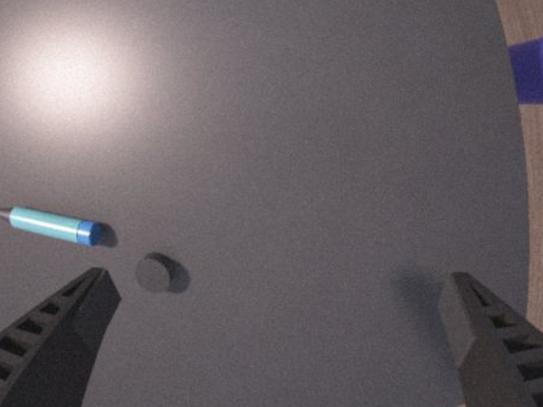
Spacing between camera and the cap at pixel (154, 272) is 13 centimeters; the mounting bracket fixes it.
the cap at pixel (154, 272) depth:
13 centimeters.
